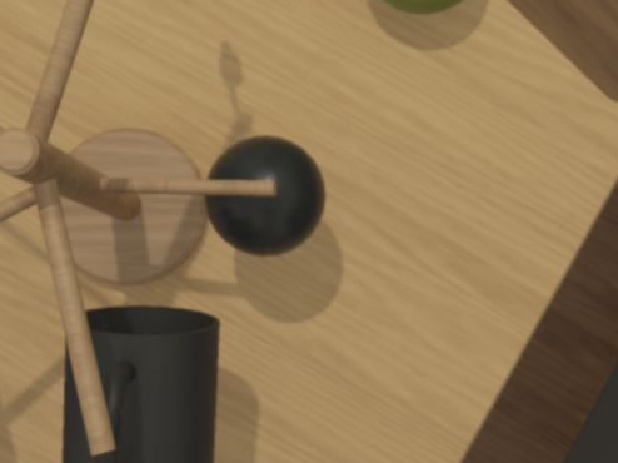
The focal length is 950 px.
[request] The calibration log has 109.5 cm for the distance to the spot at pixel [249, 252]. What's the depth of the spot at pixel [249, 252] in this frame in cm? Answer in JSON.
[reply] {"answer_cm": 109.5}
